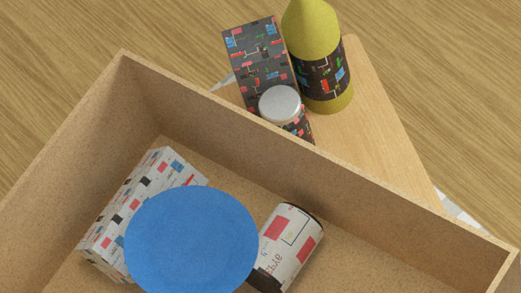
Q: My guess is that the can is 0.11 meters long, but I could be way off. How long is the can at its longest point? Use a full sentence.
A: The longest visible dimension of the can is 0.12 meters.
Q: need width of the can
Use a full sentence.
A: Width-wise, the can comes in at 0.07 meters.
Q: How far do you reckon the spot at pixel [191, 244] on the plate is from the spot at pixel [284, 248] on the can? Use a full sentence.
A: The direct distance between the spot at pixel [191, 244] on the plate and the spot at pixel [284, 248] on the can works out to 0.13 meters.
